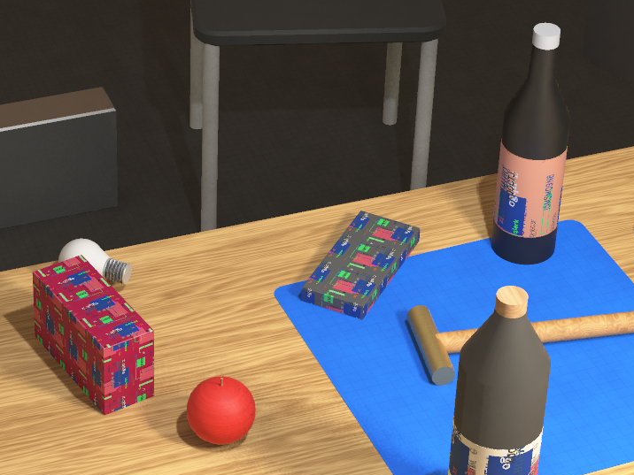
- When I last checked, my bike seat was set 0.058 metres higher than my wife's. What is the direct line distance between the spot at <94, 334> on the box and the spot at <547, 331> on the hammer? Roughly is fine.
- Around 0.5 metres
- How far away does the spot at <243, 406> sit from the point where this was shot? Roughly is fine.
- Around 2.5 metres
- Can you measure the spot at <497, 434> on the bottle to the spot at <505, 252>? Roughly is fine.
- Around 0.5 metres
